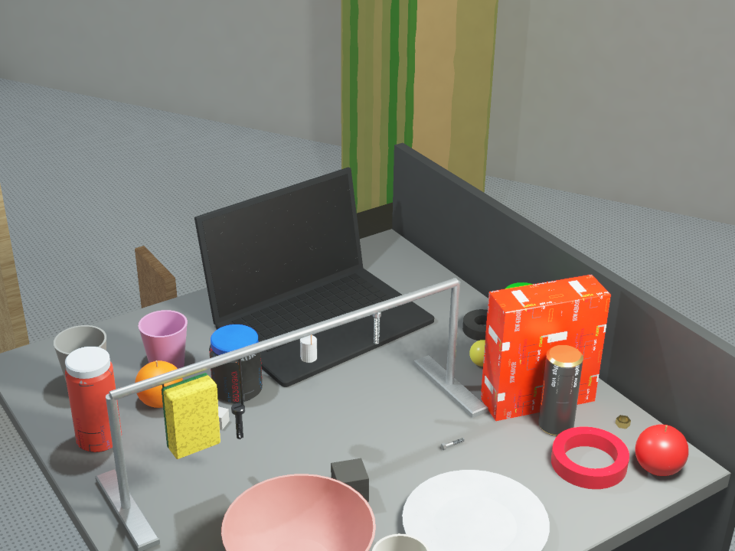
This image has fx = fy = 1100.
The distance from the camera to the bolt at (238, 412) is 5 feet.
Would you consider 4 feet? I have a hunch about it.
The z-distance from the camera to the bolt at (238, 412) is 5 feet.
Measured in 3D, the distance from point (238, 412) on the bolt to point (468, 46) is 8 feet.
